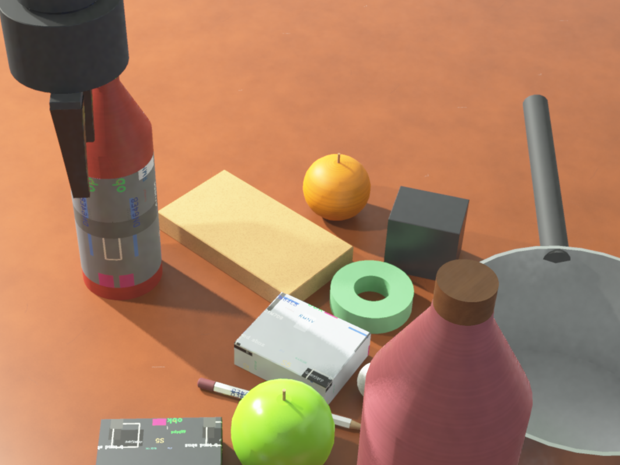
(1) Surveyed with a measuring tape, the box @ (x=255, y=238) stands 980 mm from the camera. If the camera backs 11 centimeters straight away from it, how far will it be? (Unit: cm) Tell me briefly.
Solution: That would be 109 centimeters.
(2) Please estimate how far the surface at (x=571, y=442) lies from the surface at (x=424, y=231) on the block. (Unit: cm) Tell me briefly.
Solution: I get 21.7 centimeters.
